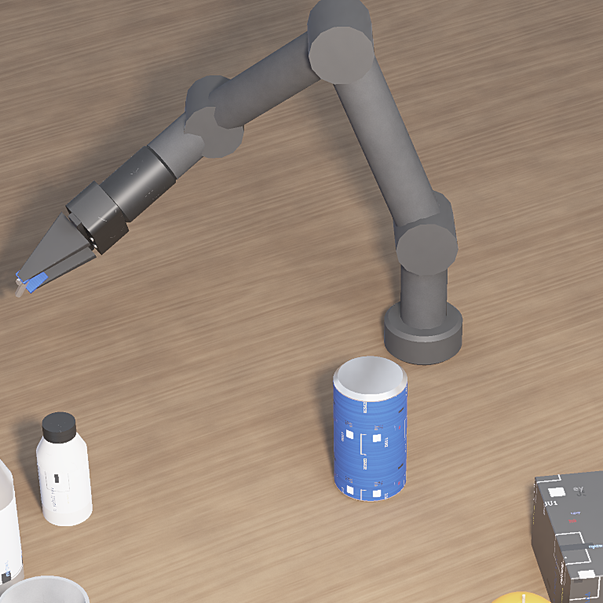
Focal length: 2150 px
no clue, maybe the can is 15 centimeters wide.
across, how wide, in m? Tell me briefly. Looks like 0.06 m.
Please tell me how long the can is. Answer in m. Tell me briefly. It measures roughly 0.13 m.
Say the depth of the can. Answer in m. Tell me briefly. The can sits about 1.9 m away.
